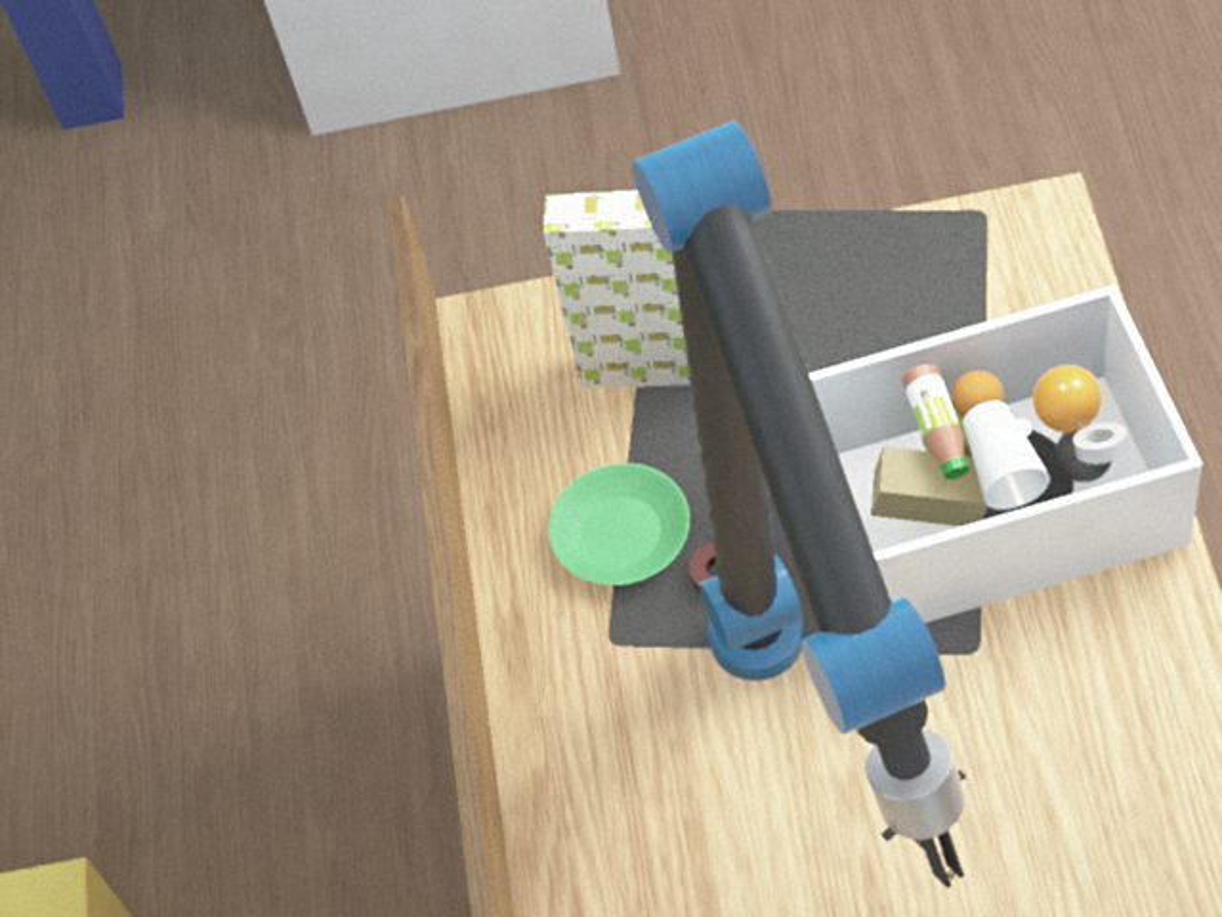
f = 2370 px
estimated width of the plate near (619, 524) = 0.17 m
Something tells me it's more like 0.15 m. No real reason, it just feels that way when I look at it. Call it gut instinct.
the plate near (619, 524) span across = 0.17 m
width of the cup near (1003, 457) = 0.07 m
